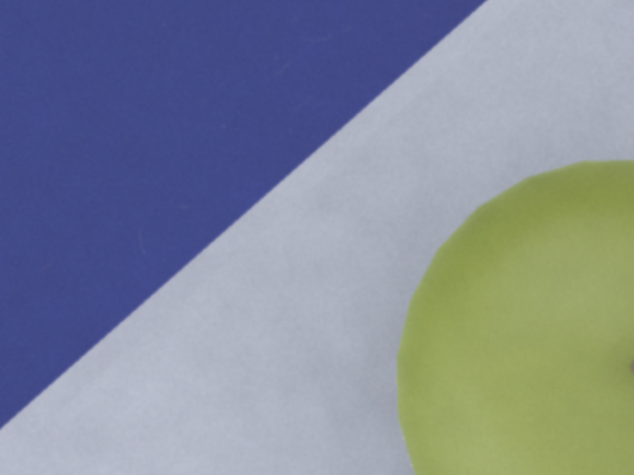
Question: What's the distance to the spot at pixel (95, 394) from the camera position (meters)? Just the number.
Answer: 0.362

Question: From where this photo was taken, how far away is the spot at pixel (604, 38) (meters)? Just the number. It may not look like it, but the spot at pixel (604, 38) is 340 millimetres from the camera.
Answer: 0.34

